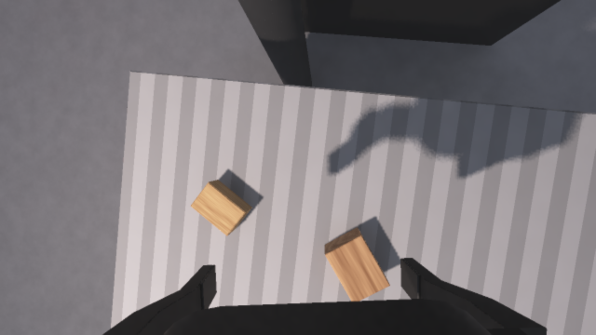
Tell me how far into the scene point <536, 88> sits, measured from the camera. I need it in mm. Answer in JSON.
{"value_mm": 848}
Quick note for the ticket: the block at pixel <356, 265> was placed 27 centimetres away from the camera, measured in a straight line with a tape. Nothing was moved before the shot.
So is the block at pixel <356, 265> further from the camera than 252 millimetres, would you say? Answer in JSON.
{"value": true}
